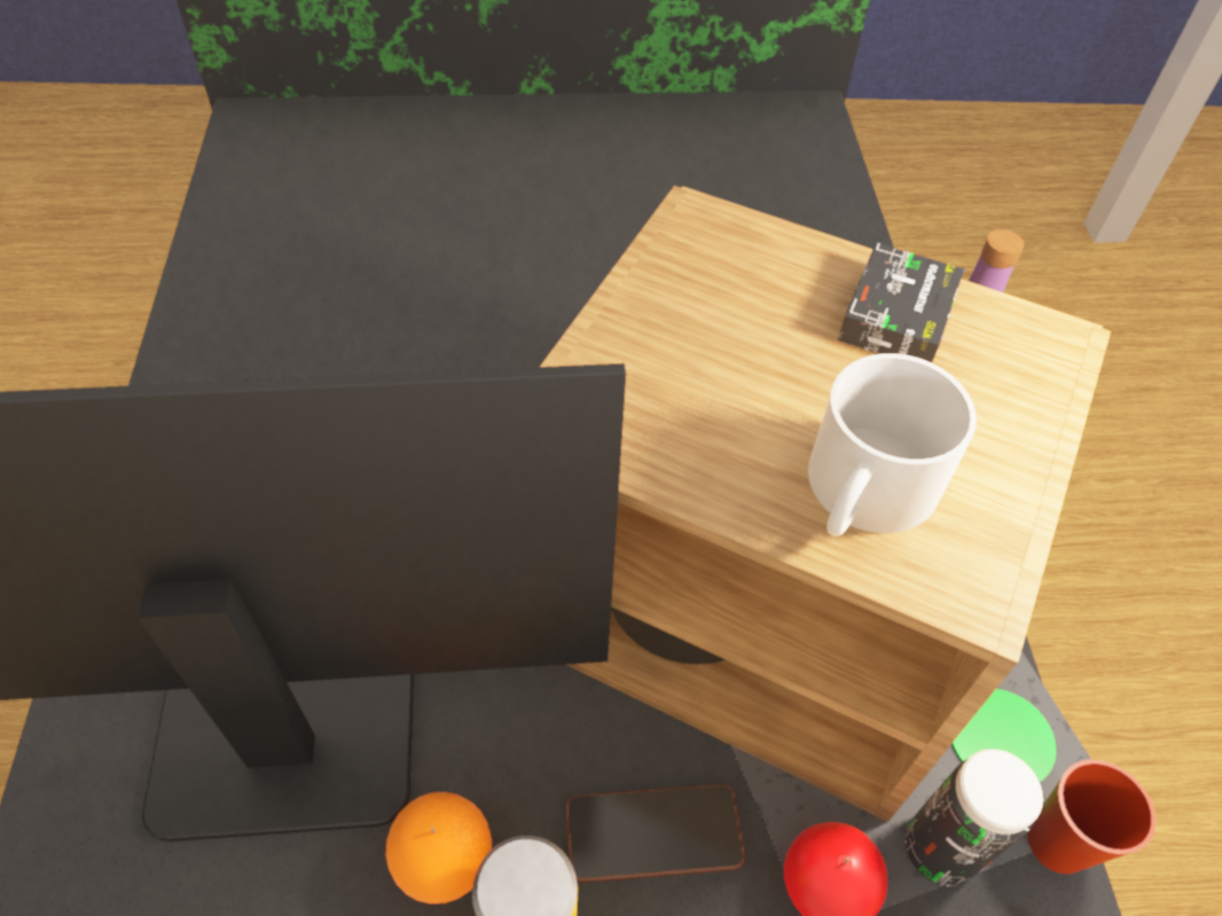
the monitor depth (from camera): 646 millimeters
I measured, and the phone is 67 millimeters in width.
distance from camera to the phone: 824 millimeters
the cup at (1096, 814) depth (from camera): 813 millimeters
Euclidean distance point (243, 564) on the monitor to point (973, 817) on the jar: 530 millimeters
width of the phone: 67 millimeters
